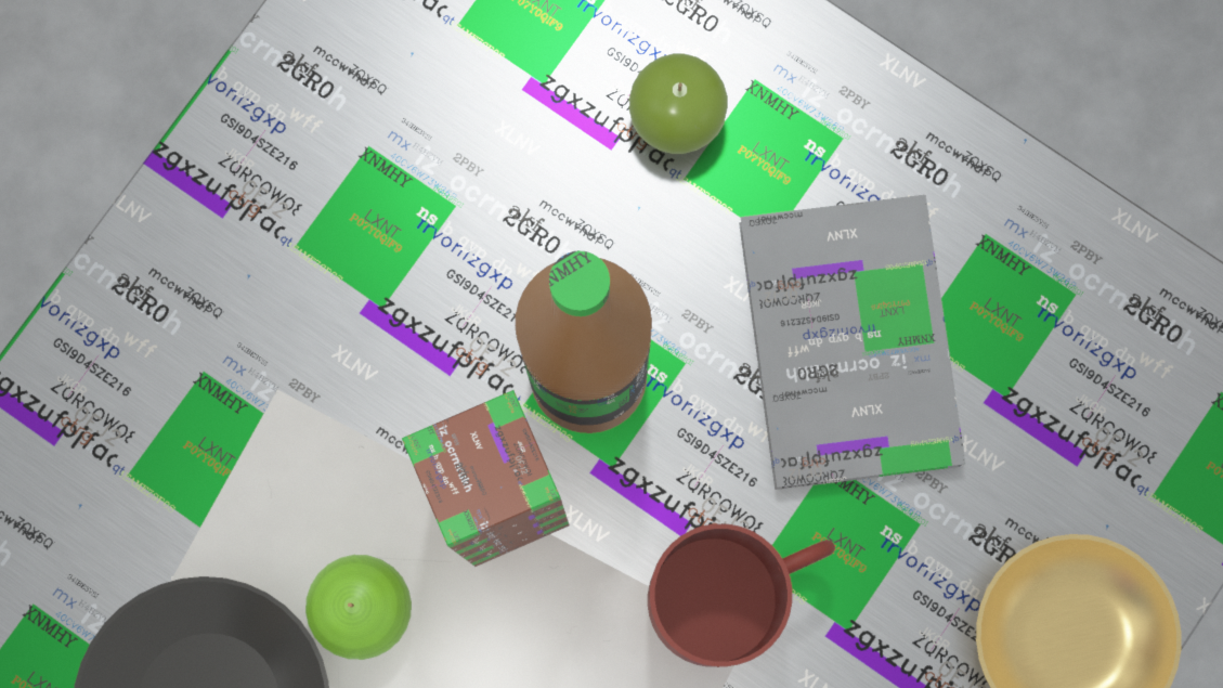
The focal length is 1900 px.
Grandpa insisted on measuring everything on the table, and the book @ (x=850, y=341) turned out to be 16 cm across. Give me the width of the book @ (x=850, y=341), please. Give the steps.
True size: about 16.0 cm (your figure)
There's nothing to calculate: the width is 16.0 cm.
